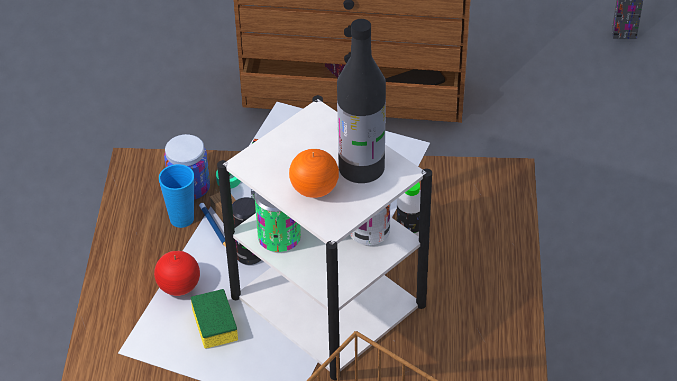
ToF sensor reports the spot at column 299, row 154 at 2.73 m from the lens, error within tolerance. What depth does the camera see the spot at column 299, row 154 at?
2.73 m
